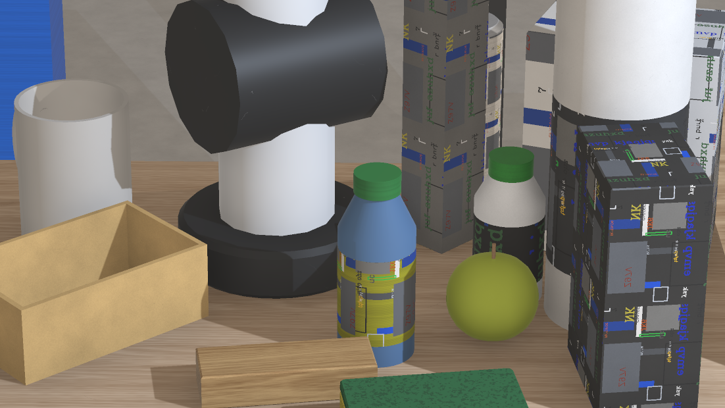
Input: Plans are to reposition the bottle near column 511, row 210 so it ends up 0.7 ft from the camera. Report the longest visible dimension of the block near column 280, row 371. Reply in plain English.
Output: The overall length of the block near column 280, row 371 works out to 0.4 ft.
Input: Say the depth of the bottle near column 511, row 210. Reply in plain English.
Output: The bottle near column 511, row 210 has a depth from the camera of 5 ft.
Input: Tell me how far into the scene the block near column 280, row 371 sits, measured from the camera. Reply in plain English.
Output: Relative to the camera, the block near column 280, row 371 sits at a depth of 4.7 ft.
